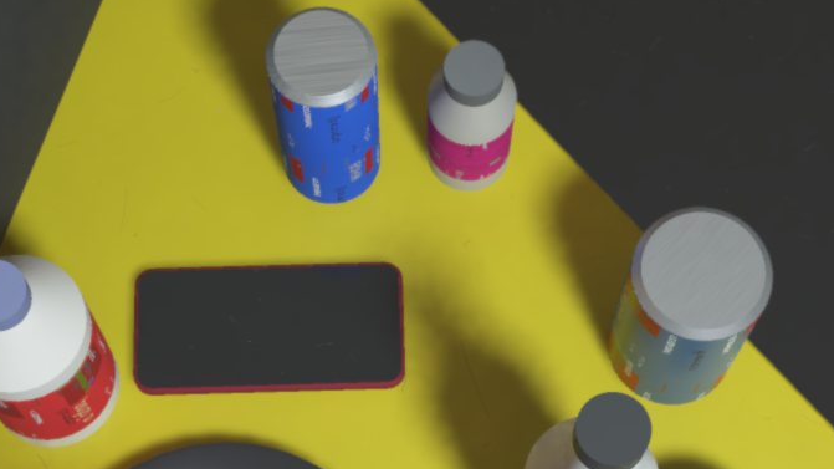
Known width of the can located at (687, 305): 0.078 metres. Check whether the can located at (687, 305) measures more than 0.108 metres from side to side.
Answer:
no
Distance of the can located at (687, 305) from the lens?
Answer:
1.057 metres
